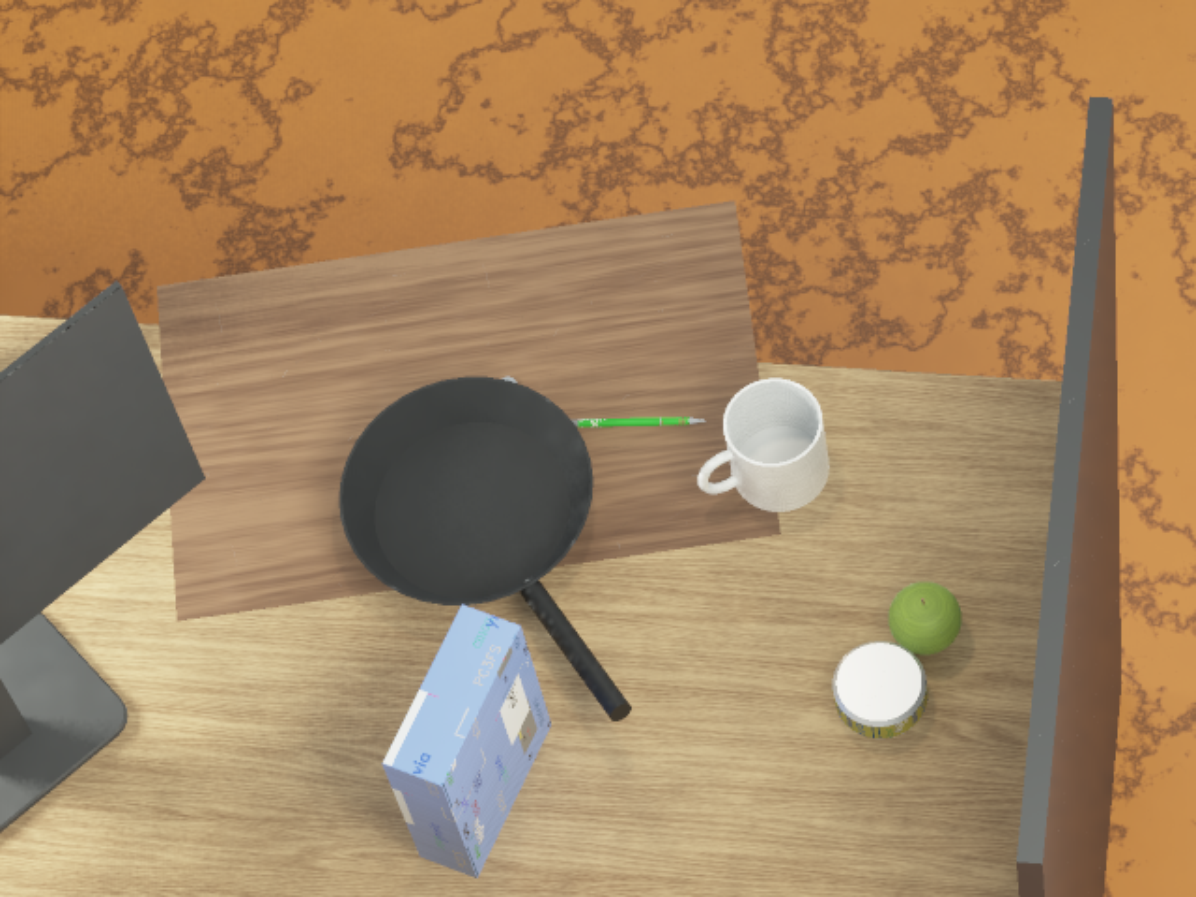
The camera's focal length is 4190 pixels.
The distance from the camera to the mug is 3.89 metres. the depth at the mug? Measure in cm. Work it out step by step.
Distance ~ 389.0 cm (from the question)
There's nothing to calculate: the depth is 389.0 cm.
